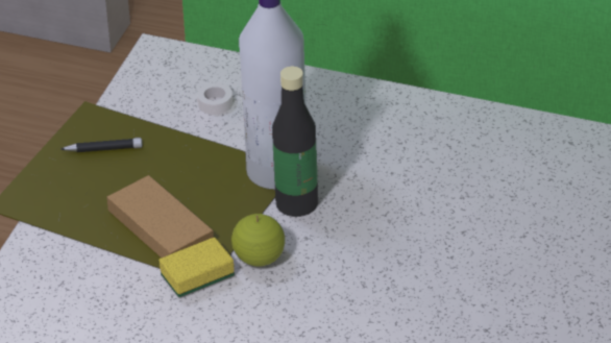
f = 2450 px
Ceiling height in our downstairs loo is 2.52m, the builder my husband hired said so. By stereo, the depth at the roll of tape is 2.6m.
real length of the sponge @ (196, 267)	0.07m.
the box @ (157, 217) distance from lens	2.46m.
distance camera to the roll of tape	2.6m.
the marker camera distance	2.56m.
